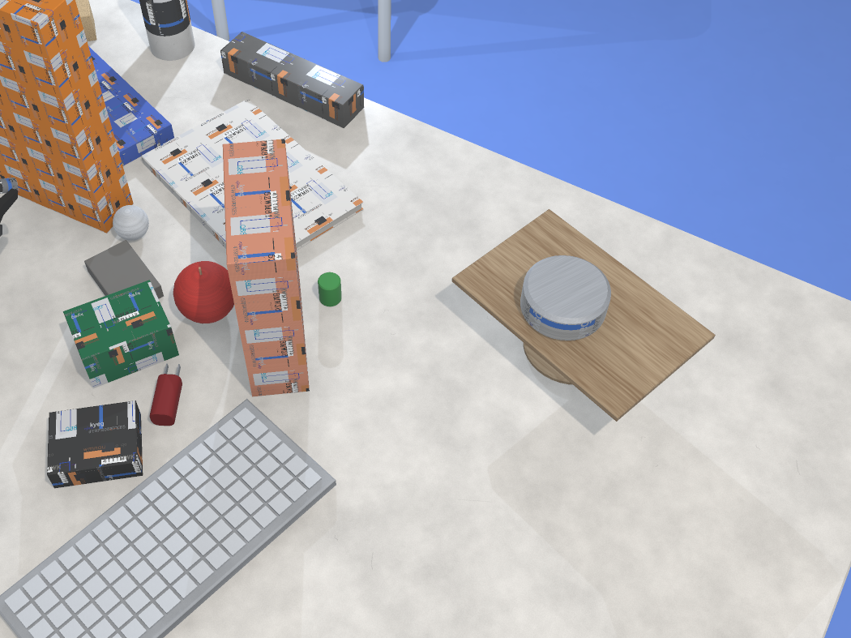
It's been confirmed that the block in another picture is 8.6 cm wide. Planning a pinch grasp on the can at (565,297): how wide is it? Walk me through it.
Distance from the camera: about 98.9 cm
Edges: (522, 289), (607, 306)
Size in pixels = sqrt((607 - 522)^2 + (306 - 289)^2) = 87 px
Focal length: about 1030 px
Real size = distance from the camera * size in pixels / focal length = 98.9 * 87 / 1030 = 8.4 cm
